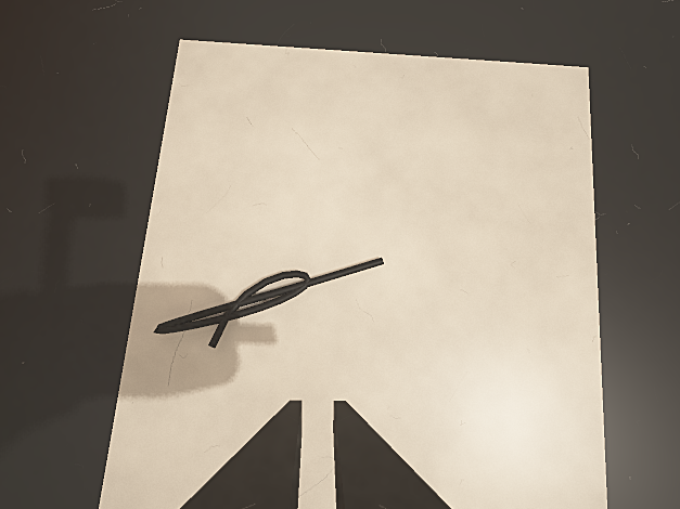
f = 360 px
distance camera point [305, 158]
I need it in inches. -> 10.4 in
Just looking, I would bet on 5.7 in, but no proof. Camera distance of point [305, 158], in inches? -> 10.4 in
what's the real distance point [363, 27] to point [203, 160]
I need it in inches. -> 6.5 in
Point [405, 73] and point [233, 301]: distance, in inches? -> 8.5 in
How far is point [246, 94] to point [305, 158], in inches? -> 2.7 in
